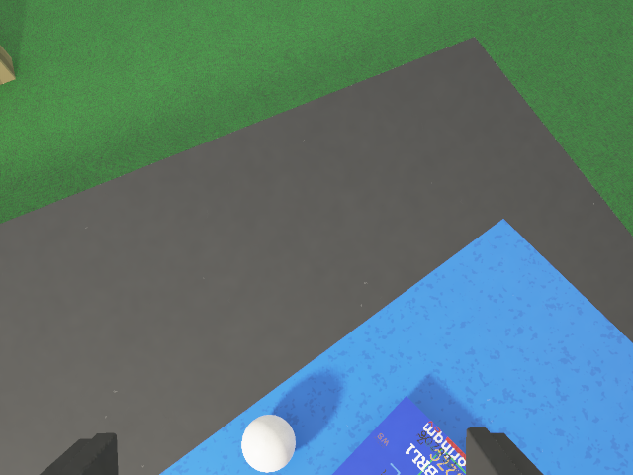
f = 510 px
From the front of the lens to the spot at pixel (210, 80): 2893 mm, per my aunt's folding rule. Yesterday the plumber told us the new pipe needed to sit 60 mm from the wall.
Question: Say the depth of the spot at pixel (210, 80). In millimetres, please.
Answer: 2893

